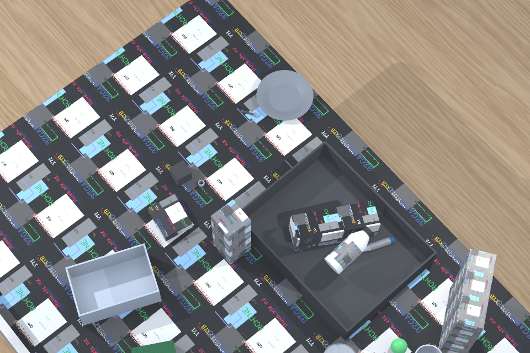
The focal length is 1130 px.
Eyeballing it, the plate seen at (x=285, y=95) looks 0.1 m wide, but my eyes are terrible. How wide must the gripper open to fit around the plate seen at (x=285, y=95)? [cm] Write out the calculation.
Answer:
Distance from the camera ≈ 298.2 cm
Endpoints: (256, 95), (313, 95)
Span in the image = 313 - 256 = 57 px
Real span = distance from the camera × span in the image / focal length = 298.2 × 57 / 1130 = 15.0 cm
